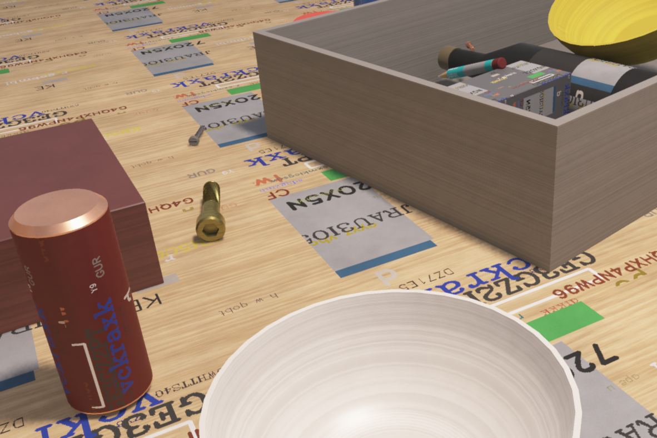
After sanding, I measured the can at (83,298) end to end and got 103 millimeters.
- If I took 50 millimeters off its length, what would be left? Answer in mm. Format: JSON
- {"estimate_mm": 53}
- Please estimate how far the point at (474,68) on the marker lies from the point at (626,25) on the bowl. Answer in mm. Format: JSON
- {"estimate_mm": 158}
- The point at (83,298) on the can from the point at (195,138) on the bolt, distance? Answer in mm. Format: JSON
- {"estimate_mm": 323}
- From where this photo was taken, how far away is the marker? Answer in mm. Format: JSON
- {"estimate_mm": 597}
